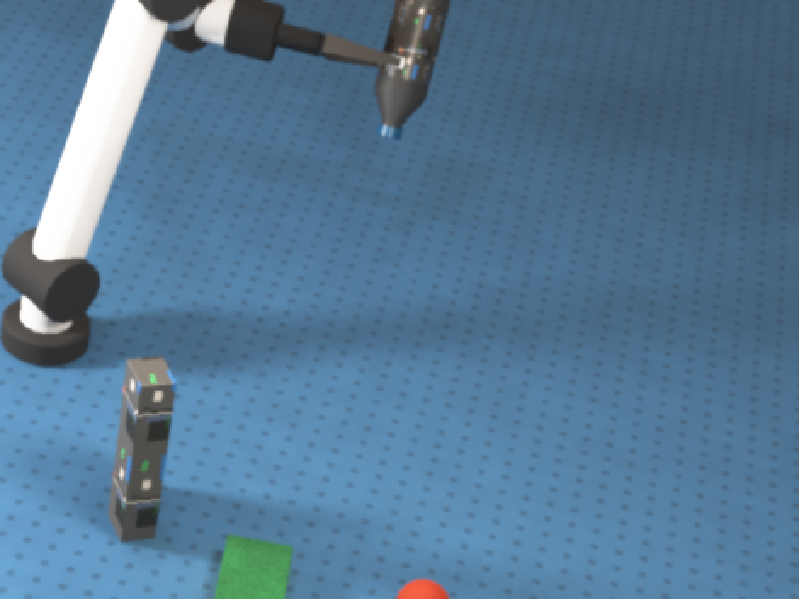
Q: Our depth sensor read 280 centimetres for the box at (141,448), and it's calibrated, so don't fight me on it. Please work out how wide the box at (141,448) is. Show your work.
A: Depth = 280.0 cm (your figure)
Endpoints: (118, 446), (165, 452)
Size in the image = sqrt((165 - 118)^2 + (452 - 446)^2) = 47 px
Focal length: about 2090 px
Actual size = depth * size in the image / focal length = 280.0 * 47 / 2090 = 6.3 cm
